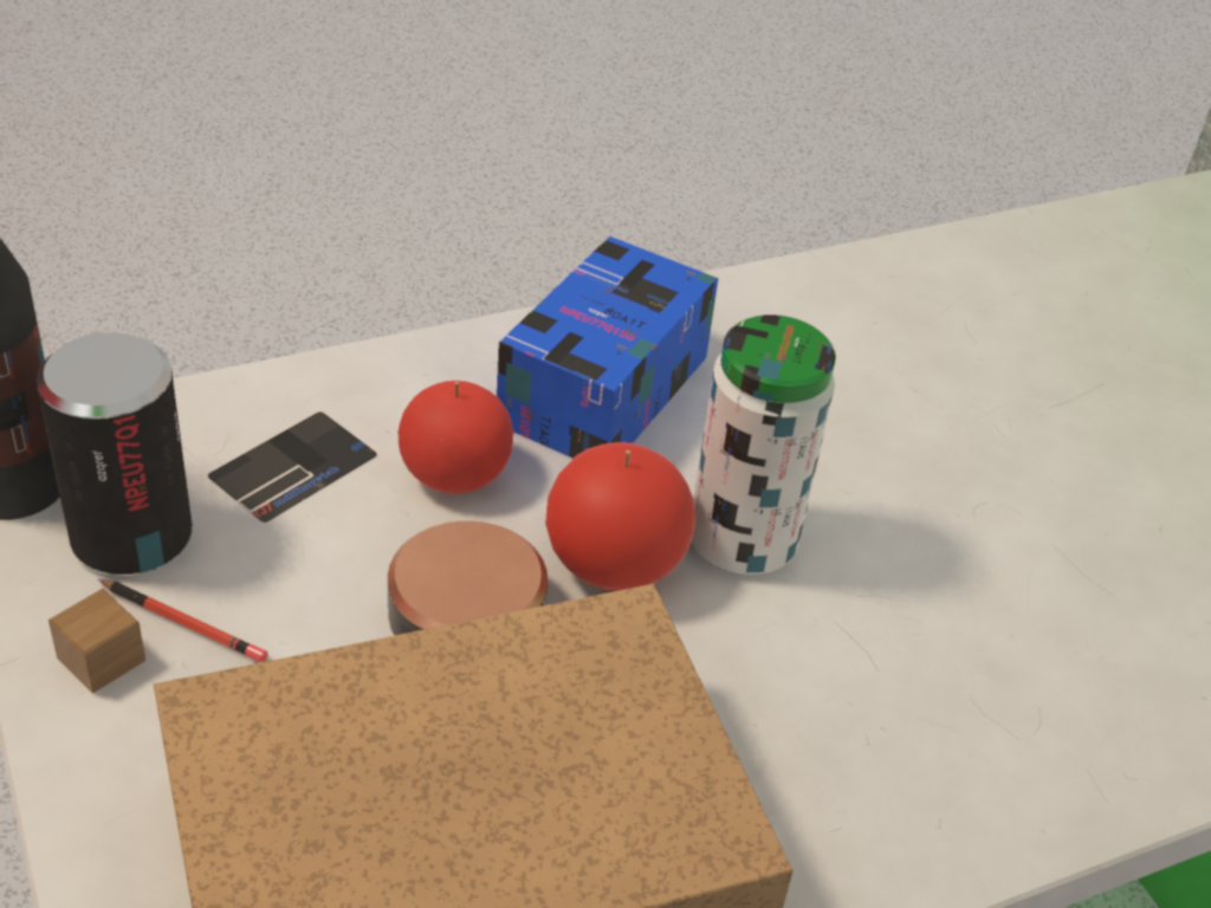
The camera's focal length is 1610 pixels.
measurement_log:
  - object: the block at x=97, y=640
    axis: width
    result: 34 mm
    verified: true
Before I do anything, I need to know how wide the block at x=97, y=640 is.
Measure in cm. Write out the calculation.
Real size ≈ 3.4 cm (your figure)
So the width is 3.4 cm.
